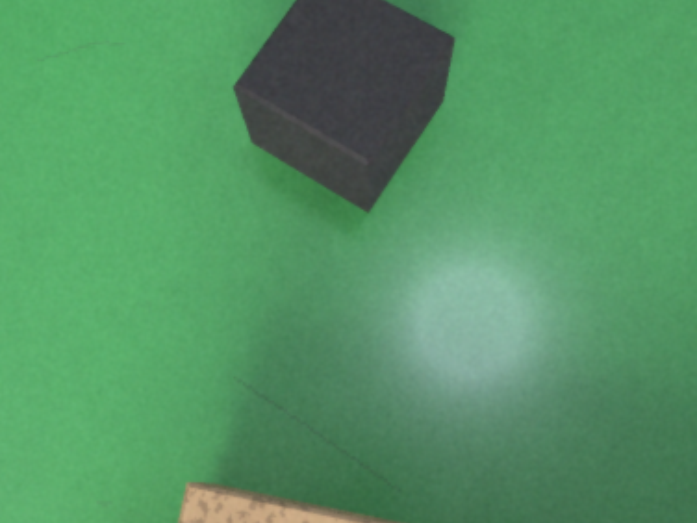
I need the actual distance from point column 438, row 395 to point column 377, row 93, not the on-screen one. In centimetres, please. About 6.5 cm.
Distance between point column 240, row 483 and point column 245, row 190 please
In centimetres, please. About 6.5 cm.
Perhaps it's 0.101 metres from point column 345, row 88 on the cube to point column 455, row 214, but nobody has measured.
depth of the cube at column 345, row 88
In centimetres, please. About 17.5 cm.
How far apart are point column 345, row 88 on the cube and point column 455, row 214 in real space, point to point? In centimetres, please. About 4.3 cm.
